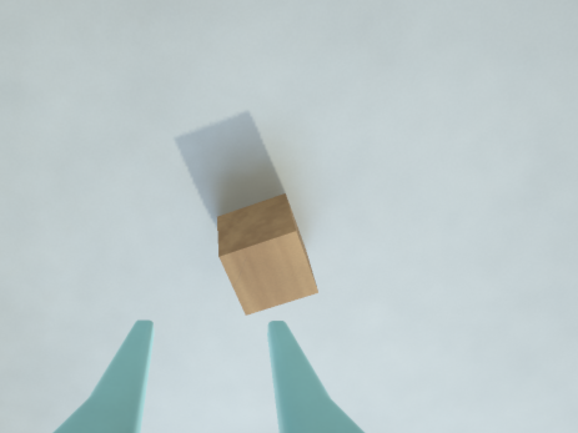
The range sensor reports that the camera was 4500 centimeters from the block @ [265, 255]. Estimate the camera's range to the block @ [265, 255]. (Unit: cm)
I think there's been a mix-up: it looks like 19.1 centimeters, not 4500 centimeters.
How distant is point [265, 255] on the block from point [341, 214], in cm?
approx 4.2 centimeters
